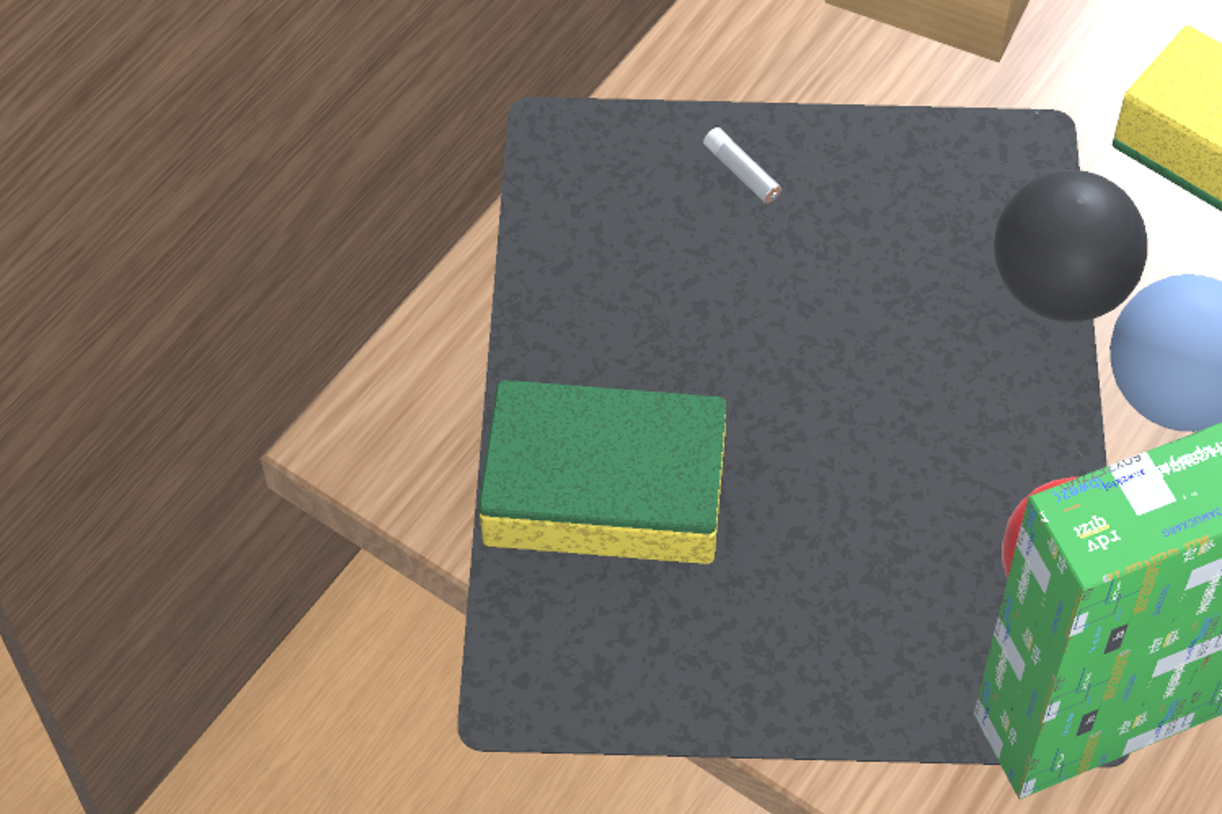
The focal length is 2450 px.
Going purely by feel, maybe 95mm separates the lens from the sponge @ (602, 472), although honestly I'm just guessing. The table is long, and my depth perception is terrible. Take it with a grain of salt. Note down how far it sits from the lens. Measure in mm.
The camera is 1000mm from the sponge @ (602, 472).
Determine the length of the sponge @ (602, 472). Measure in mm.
I make the sponge @ (602, 472) about 96mm.
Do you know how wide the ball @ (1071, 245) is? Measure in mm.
It measures about 65mm.
